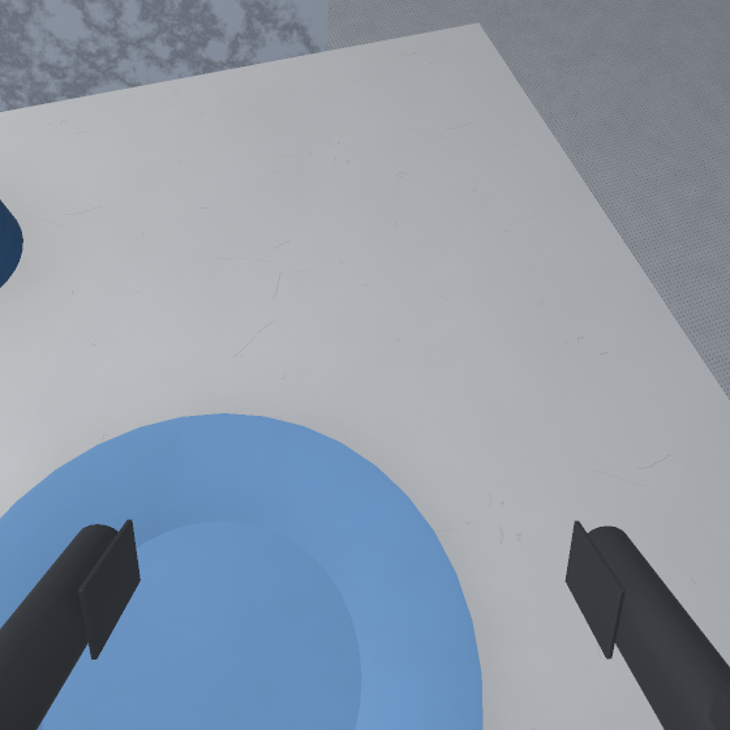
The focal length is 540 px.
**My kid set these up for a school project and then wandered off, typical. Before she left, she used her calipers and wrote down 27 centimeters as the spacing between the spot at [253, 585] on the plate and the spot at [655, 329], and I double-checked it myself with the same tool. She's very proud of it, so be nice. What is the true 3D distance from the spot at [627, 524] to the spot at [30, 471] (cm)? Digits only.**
30.4

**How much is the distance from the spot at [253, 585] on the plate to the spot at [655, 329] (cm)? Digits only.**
27

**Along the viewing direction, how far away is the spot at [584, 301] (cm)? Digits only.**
33.1

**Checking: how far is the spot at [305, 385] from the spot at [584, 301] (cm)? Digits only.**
17.8

